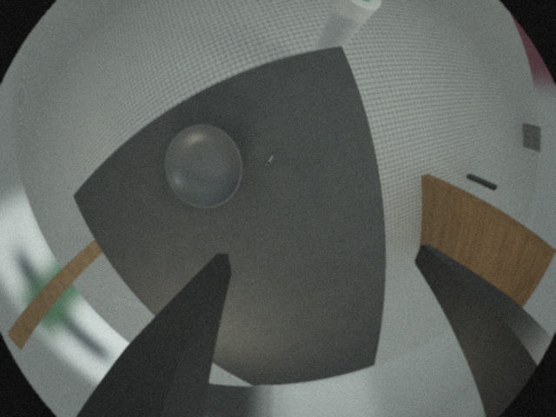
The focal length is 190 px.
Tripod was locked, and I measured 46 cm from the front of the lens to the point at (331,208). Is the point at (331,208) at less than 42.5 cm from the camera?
No.
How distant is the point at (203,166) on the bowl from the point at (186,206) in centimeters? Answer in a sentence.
Between the point at (203,166) on the bowl and the point at (186,206), the distance is 12.4 cm.
